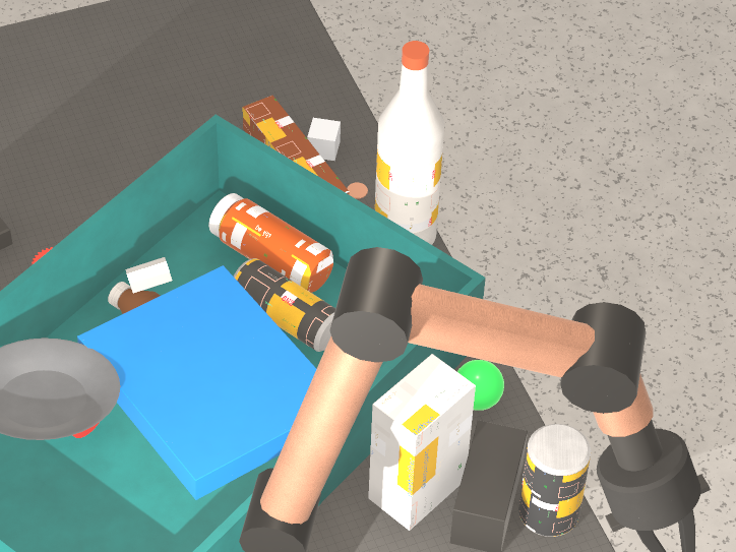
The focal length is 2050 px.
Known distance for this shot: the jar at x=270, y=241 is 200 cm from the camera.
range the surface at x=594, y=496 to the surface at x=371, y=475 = 102 cm
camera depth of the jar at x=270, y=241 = 200 cm
